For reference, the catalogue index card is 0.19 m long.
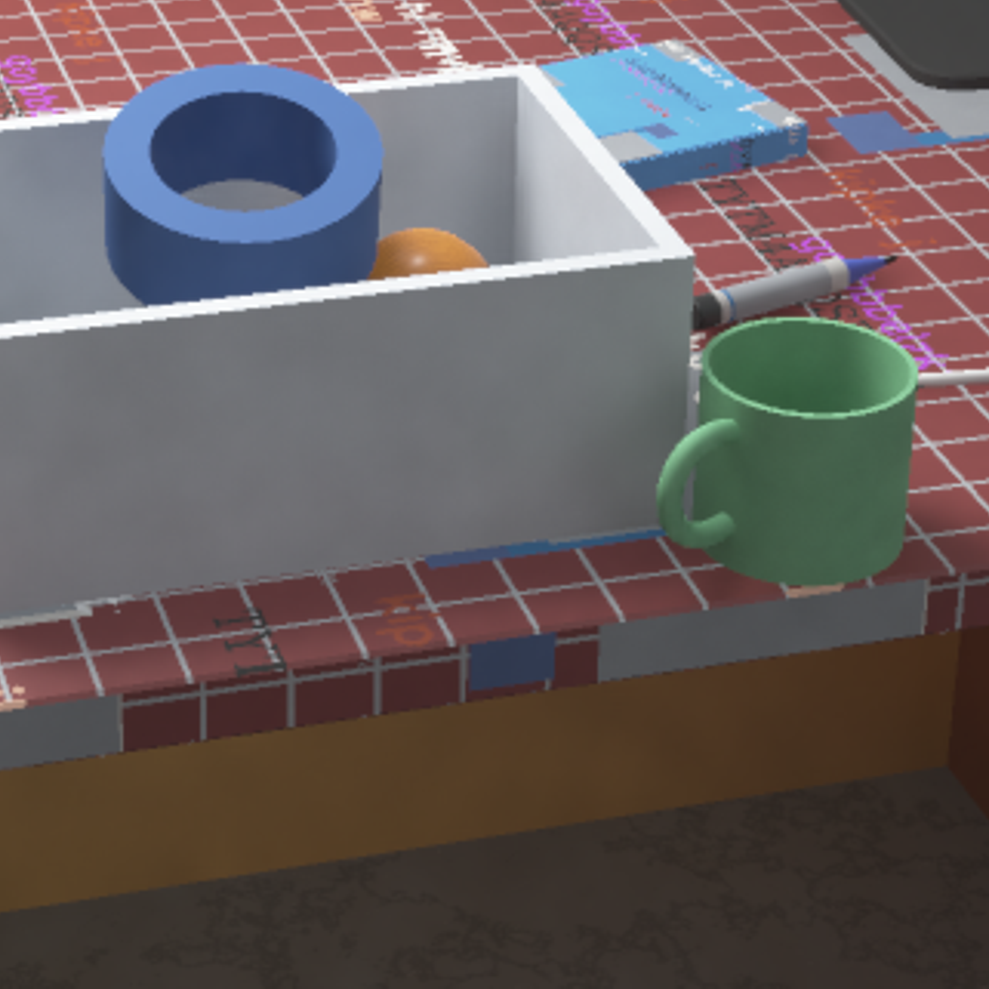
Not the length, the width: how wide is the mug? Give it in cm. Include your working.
Depth ≈ 125.6 cm
Endpoints: (684, 440), (911, 461)
Size in pixels = √((911 − 684)² + (461 − 440)²) = 228 px
Focal length ≈ 3260 px
Actual size = depth × size in pixels ÷ focal length = 125.6 × 228 ÷ 3260 = 8.8 cm
